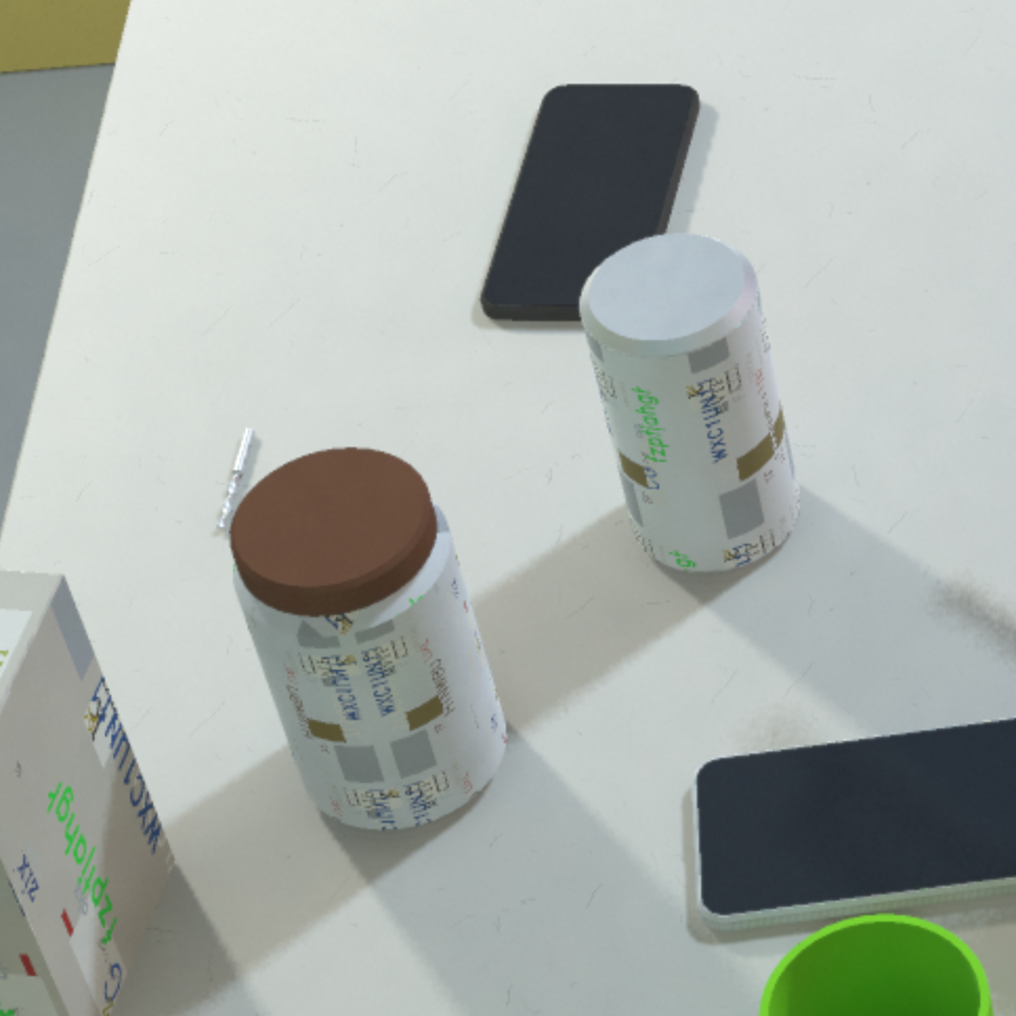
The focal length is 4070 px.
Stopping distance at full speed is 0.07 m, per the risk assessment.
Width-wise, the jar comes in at 0.08 m.
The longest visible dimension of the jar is 0.14 m.
